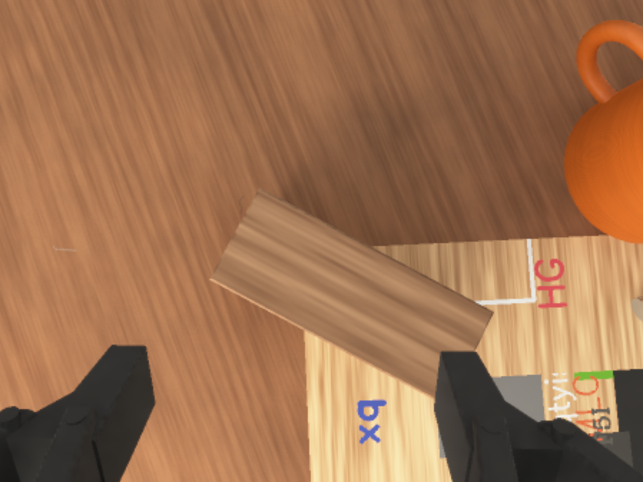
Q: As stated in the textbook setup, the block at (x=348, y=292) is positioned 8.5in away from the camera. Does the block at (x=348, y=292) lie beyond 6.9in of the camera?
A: yes
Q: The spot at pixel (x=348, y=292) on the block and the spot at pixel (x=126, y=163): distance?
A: 6.2in
